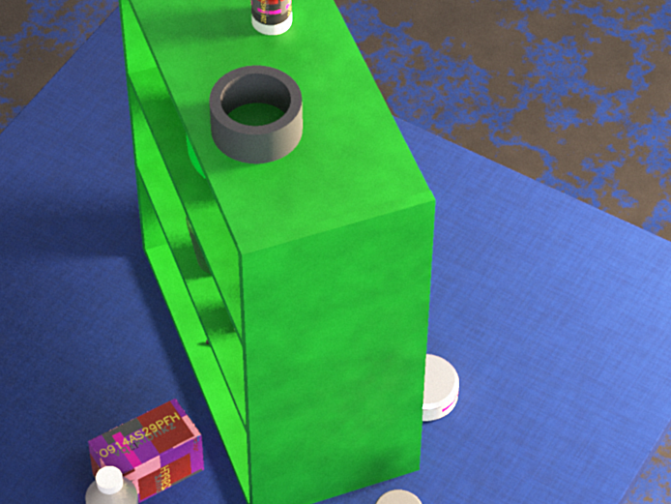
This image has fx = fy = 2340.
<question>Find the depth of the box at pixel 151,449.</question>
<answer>About 9.3 feet</answer>
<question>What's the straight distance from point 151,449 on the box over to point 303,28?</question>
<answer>About 1.8 feet</answer>
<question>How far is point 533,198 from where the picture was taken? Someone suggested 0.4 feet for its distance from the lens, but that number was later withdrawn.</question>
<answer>About 10.5 feet</answer>
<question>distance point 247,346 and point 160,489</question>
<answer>About 1.2 feet</answer>
